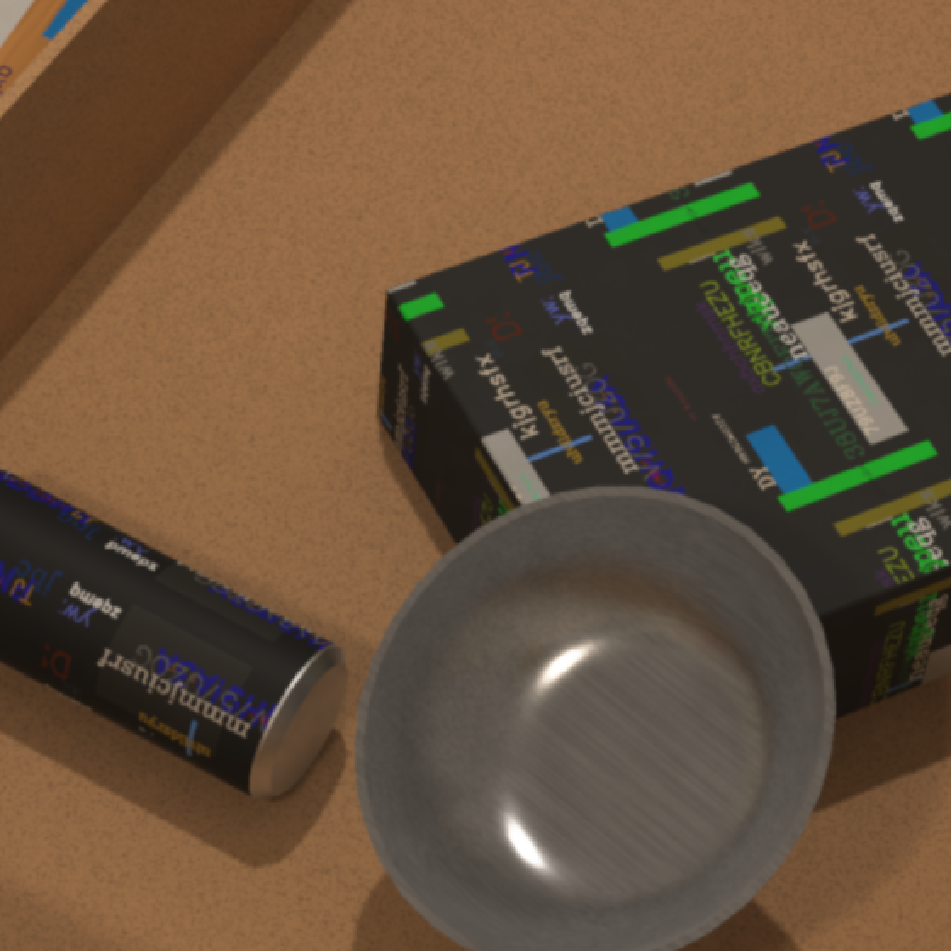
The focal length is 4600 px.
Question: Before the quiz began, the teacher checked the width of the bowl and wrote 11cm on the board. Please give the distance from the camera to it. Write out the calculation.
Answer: True span = 11.0 cm (given)
Endpoints: (416, 908), (773, 550)
Span in pixels = √((773 − 416)² + (908 − 550)²) = 506 px
Distance = focal length × true span / span in pixels = 4600 × 11.0 / 506 = 100.0 cm
